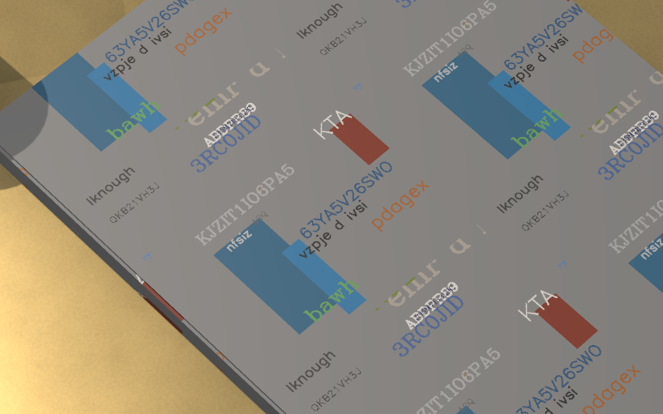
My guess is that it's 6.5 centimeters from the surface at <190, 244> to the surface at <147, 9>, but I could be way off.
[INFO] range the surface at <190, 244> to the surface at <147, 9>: 8.6 centimeters
